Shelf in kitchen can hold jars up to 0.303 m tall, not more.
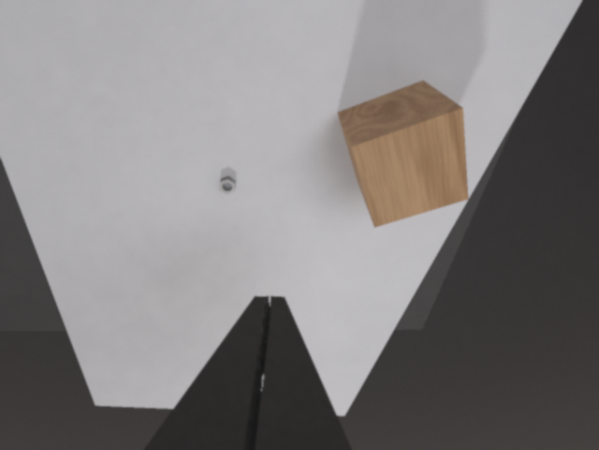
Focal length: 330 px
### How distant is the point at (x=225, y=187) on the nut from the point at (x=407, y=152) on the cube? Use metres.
0.114 m

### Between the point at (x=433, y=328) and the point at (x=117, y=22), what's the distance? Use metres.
1.9 m

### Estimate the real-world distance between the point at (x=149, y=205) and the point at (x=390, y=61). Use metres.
0.171 m

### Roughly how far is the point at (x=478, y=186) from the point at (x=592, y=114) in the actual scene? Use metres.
1.256 m

